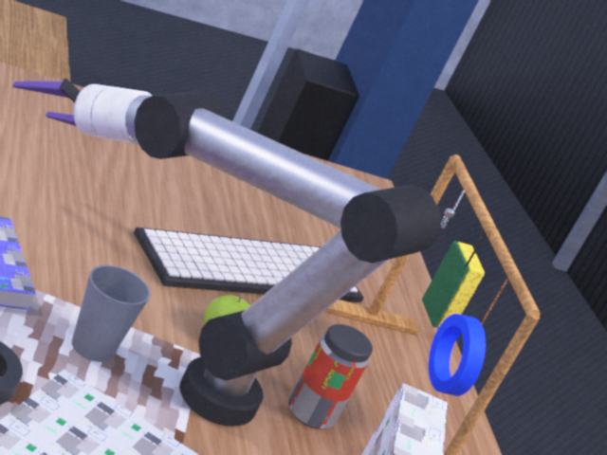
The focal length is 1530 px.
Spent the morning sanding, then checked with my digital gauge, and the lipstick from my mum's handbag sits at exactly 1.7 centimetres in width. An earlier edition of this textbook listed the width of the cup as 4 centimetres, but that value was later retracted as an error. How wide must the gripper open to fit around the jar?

7 centimetres

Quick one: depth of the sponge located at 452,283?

216 centimetres

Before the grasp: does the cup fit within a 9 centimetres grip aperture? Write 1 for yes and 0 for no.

1

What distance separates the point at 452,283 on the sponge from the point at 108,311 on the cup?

51 centimetres

